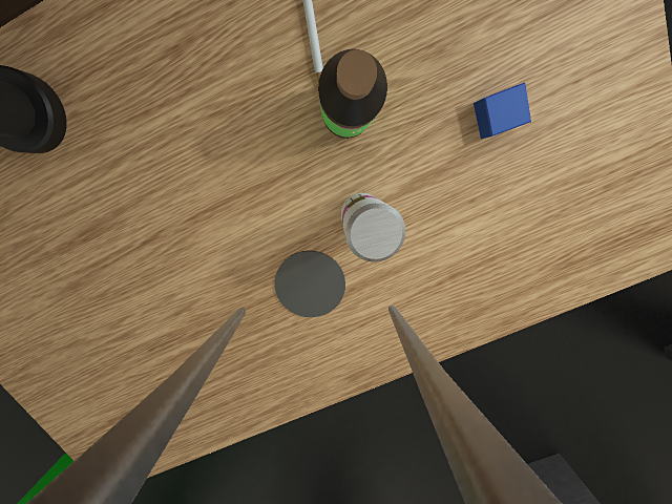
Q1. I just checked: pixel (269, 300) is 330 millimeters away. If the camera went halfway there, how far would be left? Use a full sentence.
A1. That would be 165 millimeters.

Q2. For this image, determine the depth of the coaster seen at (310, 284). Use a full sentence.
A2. The distance from the camera to the coaster seen at (310, 284) is 322 millimeters.

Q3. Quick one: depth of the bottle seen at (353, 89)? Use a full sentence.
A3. The camera sees the bottle seen at (353, 89) at a depth of 173 millimeters.

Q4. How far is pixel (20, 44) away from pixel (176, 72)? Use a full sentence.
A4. The segment joining pixel (20, 44) and pixel (176, 72) has a length of 140 millimeters.

